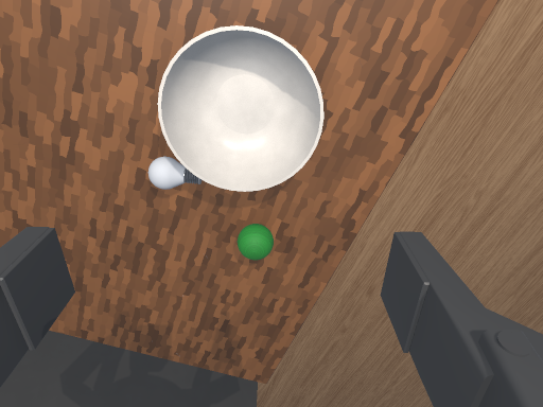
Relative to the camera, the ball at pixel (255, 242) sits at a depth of 38.8 centimetres.
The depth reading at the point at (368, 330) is 147.4 centimetres.
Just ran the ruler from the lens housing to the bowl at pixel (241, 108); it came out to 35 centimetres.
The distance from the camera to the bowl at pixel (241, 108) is 35 centimetres.
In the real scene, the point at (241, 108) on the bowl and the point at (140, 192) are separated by 15.7 centimetres, point to point.
